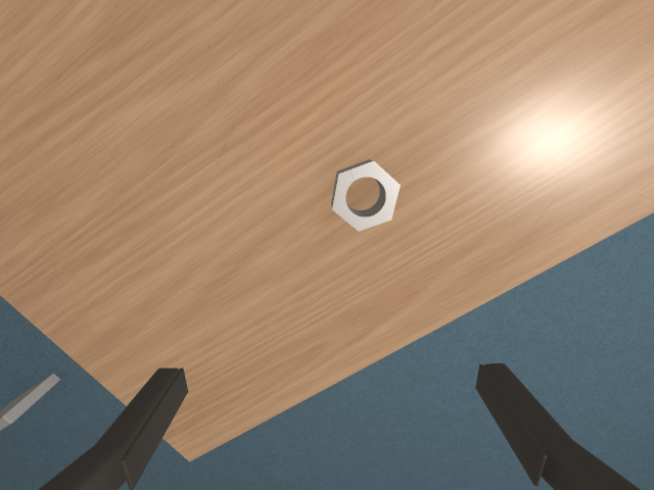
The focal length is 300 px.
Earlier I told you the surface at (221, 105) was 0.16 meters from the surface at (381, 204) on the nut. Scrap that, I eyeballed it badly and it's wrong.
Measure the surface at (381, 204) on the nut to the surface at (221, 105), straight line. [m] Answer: 0.118 meters
